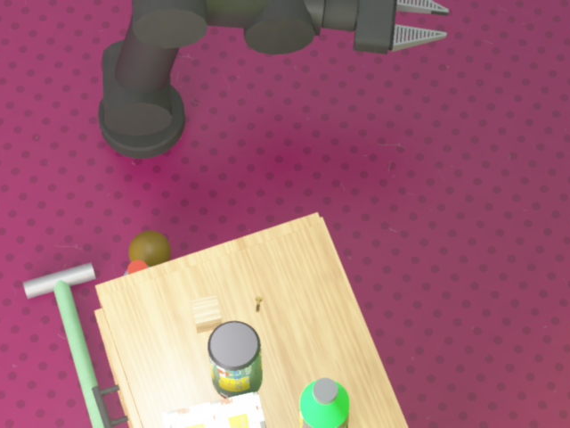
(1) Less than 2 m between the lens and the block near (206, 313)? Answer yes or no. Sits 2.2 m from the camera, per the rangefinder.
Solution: no
